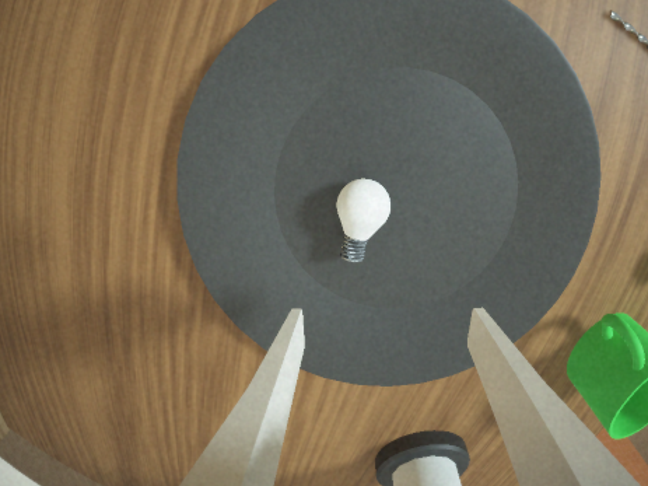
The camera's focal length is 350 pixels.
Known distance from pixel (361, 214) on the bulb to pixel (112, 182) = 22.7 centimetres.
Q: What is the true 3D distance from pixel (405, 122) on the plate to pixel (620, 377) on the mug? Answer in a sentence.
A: Going straight from pixel (405, 122) on the plate to pixel (620, 377) on the mug covers 31.8 centimetres.
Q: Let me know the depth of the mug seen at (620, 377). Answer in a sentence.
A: Relative to the camera, the mug seen at (620, 377) sits at a depth of 24 centimetres.
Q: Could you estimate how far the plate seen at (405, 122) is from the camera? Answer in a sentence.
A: The plate seen at (405, 122) sits 24.5 centimetres from the camera.
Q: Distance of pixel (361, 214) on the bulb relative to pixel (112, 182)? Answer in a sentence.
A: Pixel (361, 214) on the bulb and pixel (112, 182) are 22.7 centimetres apart.
